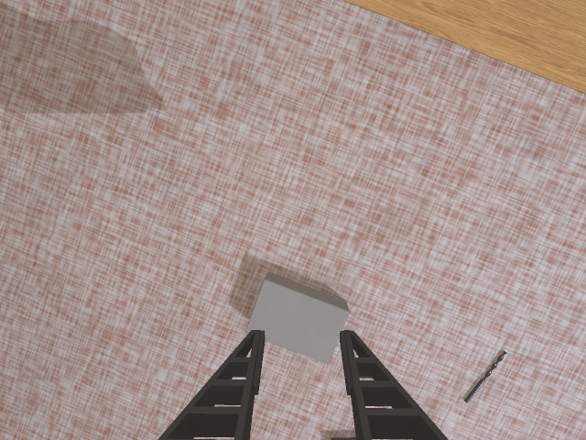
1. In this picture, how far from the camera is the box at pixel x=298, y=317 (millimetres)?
About 304 millimeters
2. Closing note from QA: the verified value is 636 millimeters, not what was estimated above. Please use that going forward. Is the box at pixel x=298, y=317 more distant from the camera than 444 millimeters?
Yes
